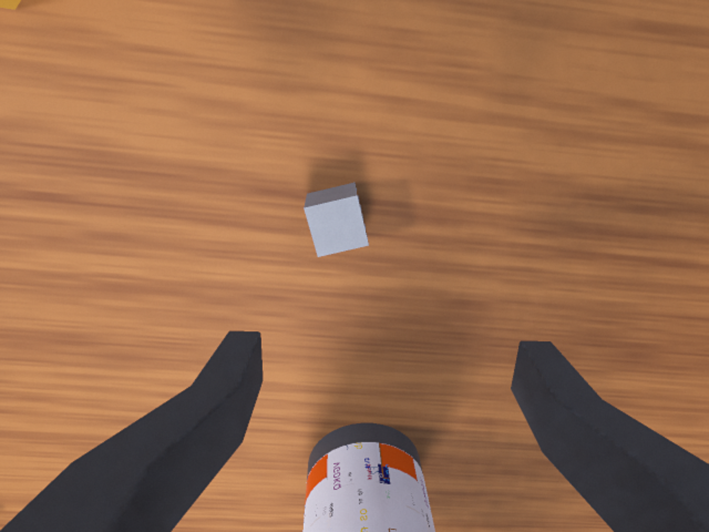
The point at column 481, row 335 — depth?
about 24.7 cm
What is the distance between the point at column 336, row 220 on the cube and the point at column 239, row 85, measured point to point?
about 6.9 cm
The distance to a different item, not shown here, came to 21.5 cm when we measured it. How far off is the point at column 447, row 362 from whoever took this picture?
about 25.3 cm
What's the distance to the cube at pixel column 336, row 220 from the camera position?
about 19.3 cm
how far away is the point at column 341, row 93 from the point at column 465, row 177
about 6.8 cm
